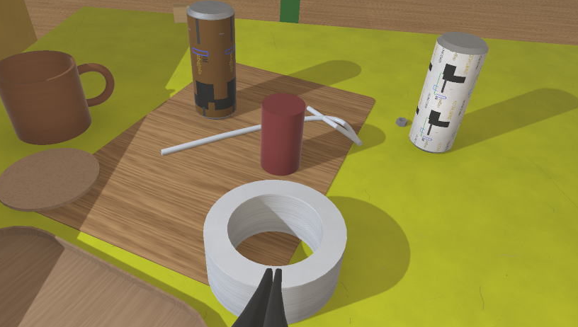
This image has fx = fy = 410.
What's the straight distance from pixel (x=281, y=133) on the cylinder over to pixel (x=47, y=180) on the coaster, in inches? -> Approximately 9.4 inches
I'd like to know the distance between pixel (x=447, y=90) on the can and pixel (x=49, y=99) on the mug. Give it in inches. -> Approximately 16.7 inches
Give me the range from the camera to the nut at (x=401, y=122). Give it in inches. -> Approximately 21.2 inches
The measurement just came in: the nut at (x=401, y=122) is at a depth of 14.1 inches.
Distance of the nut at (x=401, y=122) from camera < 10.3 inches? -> No
